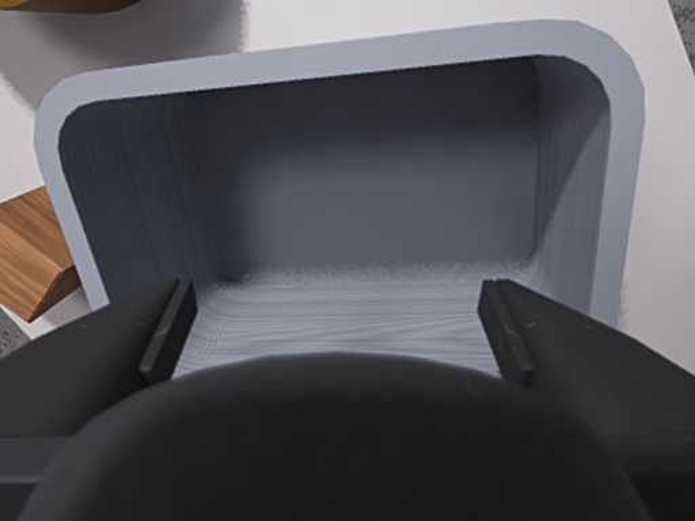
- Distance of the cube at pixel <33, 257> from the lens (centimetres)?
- 18.3 cm
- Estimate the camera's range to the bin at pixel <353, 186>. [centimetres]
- 18.6 cm
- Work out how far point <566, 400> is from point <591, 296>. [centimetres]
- 5.7 cm
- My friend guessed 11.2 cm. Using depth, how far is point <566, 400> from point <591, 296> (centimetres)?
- 5.7 cm
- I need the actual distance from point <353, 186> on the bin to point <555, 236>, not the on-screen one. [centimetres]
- 7.5 cm
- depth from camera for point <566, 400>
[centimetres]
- 6.9 cm
